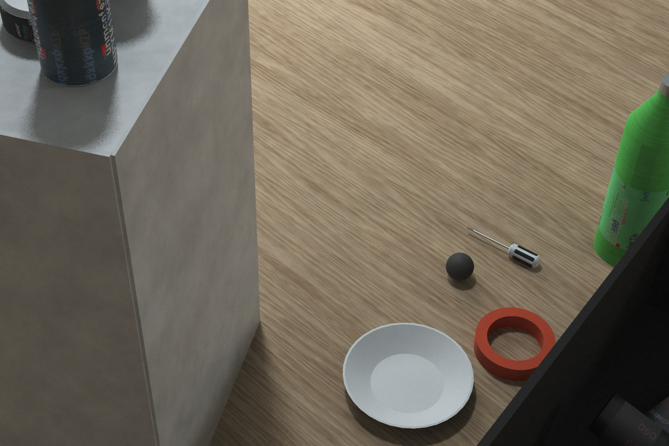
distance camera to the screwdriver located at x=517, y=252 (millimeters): 1634
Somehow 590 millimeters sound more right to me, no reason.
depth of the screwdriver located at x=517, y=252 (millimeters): 1634
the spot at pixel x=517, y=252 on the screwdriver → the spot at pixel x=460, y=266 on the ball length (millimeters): 99
